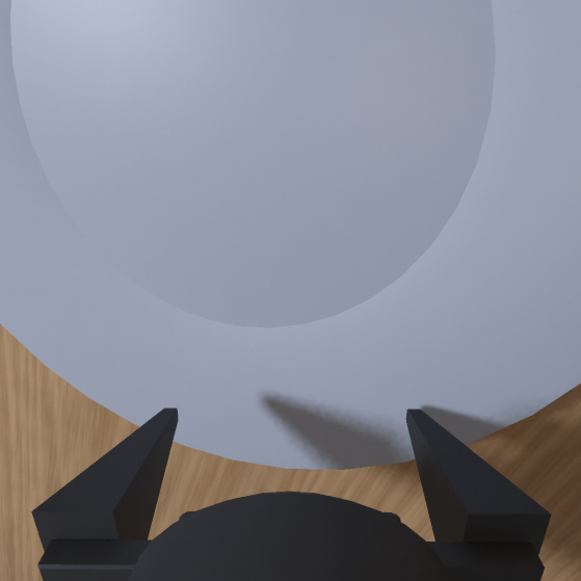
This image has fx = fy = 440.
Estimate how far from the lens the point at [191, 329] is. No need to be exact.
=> About 15cm
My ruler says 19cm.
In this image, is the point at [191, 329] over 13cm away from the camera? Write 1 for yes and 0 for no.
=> 1
